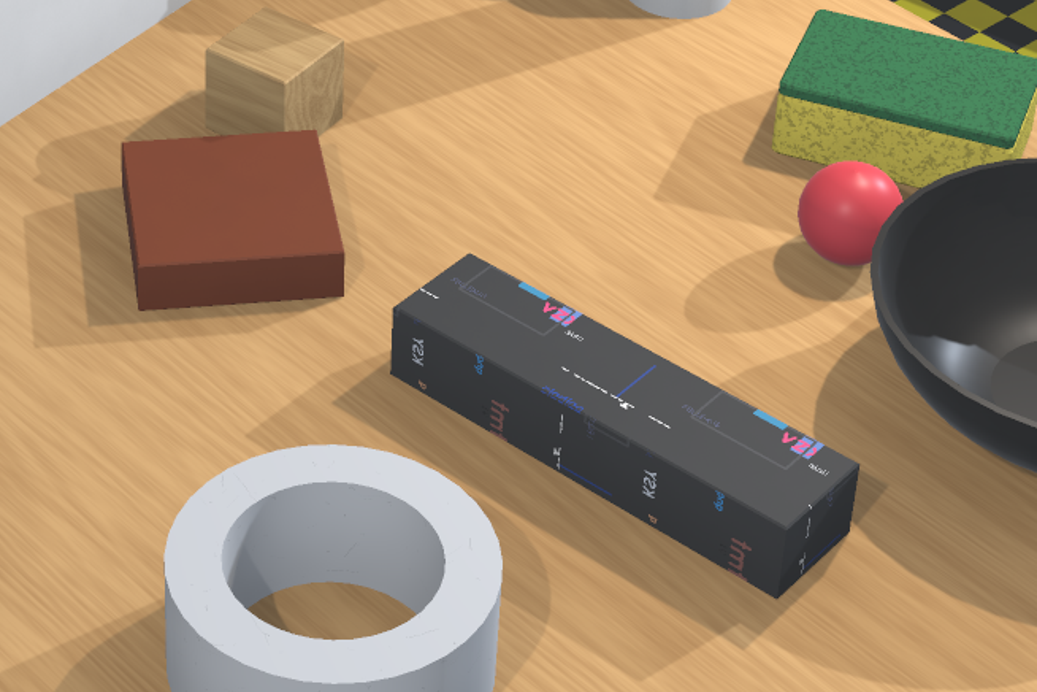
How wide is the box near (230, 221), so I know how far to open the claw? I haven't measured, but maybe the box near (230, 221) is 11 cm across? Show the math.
Distance from the camera ~ 119.6 cm
Endpoints: (126, 226), (335, 212)
Size in the image = sqrt((335 - 126)**2 + (226 - 212)**2) = 209 px
Focal length ~ 2950 px
Actual size = distance from the camera * size in the image / focal length = 119.6 * 209 / 2950 = 8.5 cm
